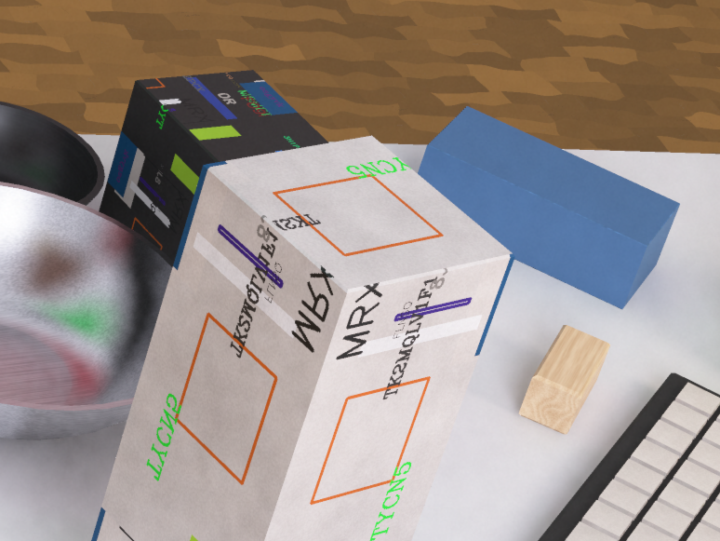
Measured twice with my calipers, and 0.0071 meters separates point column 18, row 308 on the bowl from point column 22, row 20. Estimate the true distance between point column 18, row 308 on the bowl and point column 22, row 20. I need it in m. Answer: It looks closer to 1.91 meters, so I'd double-check that 0.0071 meters.
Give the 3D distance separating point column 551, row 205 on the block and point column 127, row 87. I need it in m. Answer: 1.72 meters.
